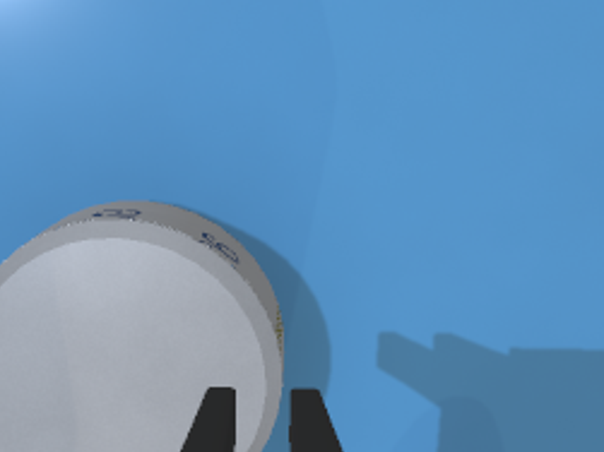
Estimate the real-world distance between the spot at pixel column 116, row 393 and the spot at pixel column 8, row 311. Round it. 0.03 m
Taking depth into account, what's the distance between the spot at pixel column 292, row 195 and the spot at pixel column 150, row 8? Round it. 0.06 m
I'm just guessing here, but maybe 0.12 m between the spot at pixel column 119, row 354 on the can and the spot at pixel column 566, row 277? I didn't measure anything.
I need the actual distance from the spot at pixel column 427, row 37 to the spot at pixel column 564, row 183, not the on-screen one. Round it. 0.06 m
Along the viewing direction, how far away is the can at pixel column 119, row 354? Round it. 0.21 m
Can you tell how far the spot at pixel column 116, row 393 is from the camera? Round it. 0.22 m
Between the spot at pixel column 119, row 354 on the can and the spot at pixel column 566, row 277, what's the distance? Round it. 0.13 m
